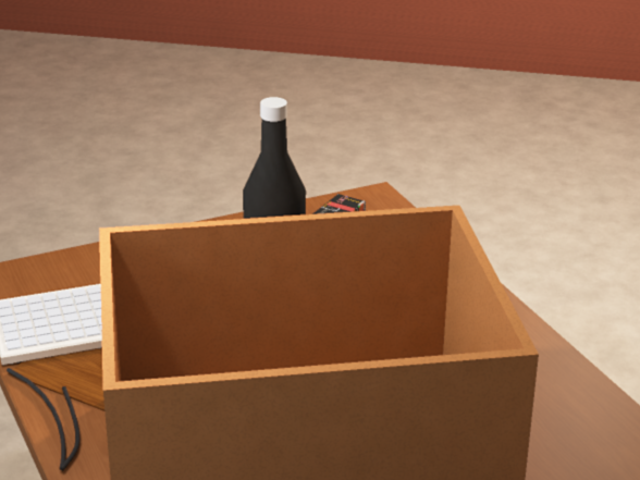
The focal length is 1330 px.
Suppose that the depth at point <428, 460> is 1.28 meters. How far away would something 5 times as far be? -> That would be 6.4 meters.
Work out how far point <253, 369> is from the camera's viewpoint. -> Depth: 1.55 meters.
